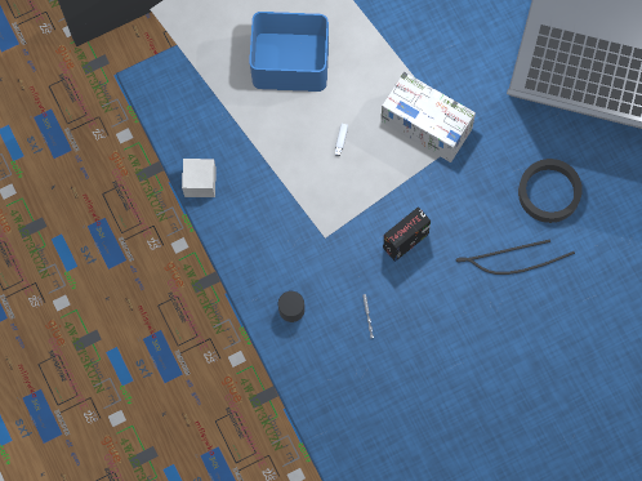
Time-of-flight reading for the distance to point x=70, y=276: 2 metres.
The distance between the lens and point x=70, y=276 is 2 metres.
